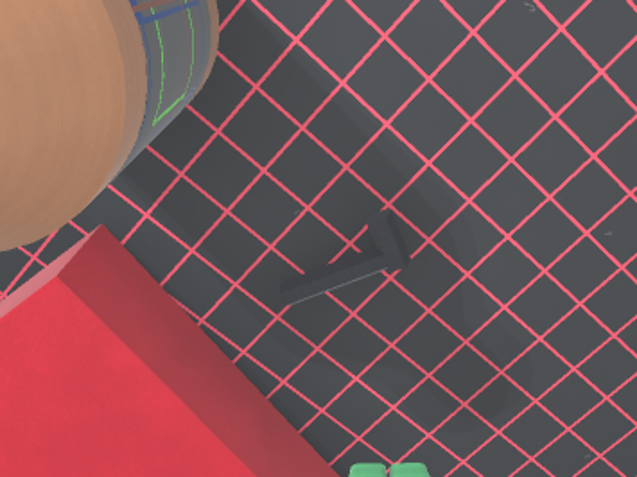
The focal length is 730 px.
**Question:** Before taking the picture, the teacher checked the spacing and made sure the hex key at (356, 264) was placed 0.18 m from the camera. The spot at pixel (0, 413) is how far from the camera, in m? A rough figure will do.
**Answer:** 0.17

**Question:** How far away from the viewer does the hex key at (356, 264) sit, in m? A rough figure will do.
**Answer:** 0.18

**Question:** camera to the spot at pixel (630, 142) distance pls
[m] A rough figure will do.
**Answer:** 0.17

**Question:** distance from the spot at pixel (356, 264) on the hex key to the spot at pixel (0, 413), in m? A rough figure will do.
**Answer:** 0.09

